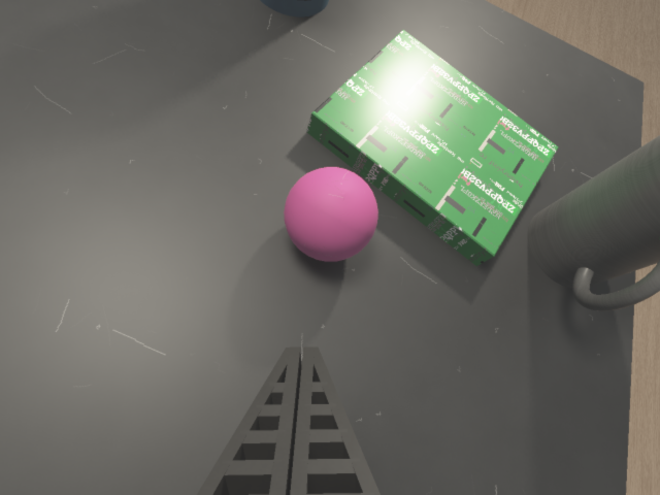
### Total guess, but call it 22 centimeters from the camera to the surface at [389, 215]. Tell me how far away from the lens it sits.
Roughly 29 centimeters.

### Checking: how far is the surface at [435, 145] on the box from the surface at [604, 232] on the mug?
Roughly 12.1 centimeters.

